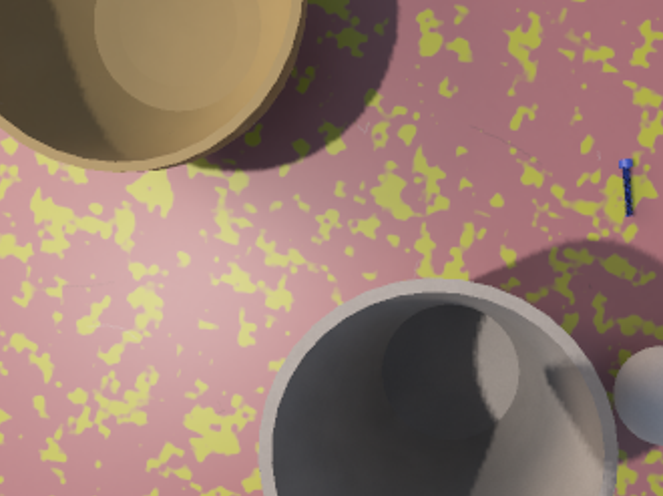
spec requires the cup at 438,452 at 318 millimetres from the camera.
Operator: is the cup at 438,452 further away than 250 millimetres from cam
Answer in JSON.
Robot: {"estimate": false}
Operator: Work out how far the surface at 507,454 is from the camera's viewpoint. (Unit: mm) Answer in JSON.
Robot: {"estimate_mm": 189}
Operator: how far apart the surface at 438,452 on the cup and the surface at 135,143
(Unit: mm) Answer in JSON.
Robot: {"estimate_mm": 146}
